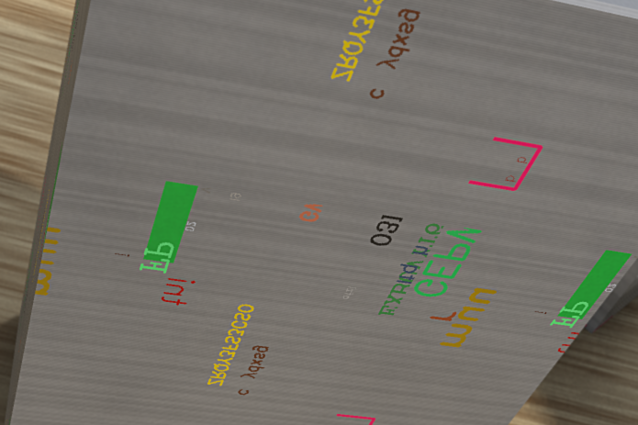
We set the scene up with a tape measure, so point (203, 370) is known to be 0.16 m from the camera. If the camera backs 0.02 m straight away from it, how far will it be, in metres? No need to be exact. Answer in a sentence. It works out to 0.18 m.
